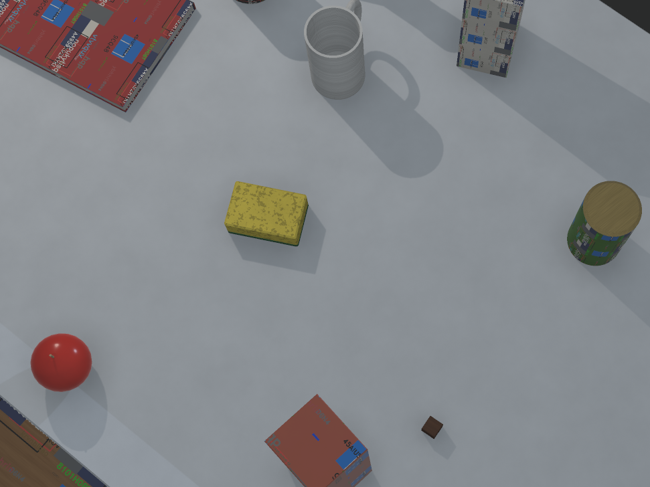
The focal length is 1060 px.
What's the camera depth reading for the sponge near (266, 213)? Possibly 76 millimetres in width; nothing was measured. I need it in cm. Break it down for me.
Physical size ≈ 6.2 cm
Edges: (261, 238), (271, 188)
Size in pixels = √((271 − 261)² + (238 − 188)²) = 51 px
Distance from the camera = focal length × physical size / size in pixels = 1060 × 6.2 / 51 = 128.9 cm
